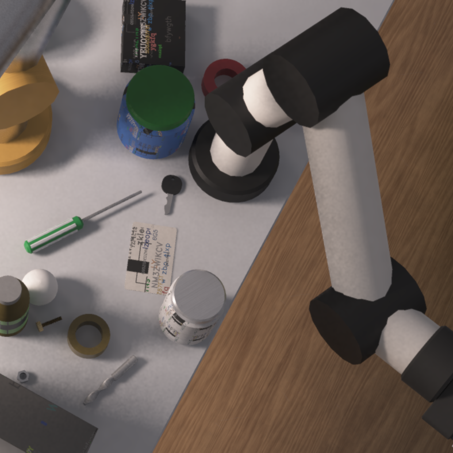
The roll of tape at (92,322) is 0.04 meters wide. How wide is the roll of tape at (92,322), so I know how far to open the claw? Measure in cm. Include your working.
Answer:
Real size = 4.0 cm (as stated)
Answer: 4.0 cm
